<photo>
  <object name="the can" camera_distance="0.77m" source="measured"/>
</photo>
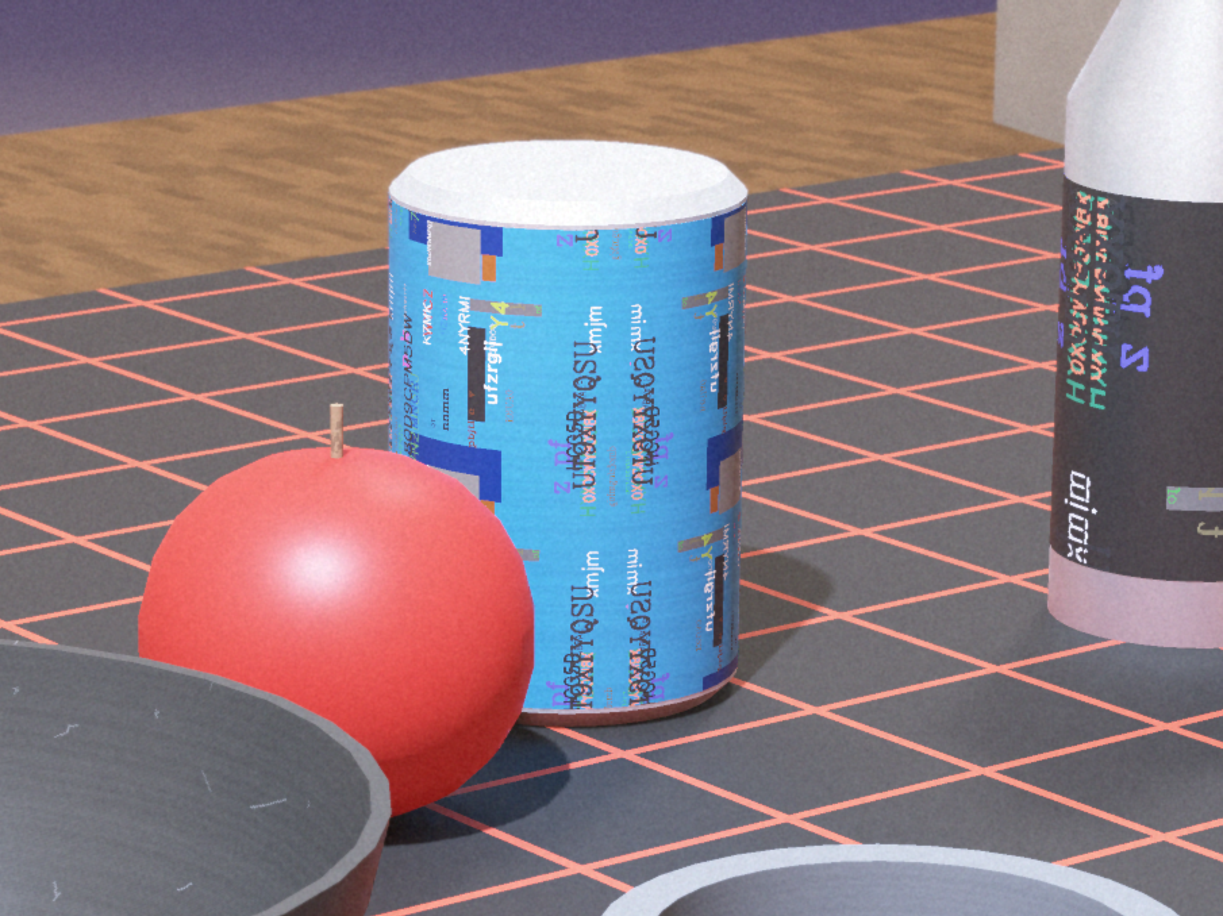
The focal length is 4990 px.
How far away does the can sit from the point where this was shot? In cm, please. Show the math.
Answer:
Distance from the camera: about 77.0 cm (given)
There's nothing to calculate: the depth is 77.0 cm.
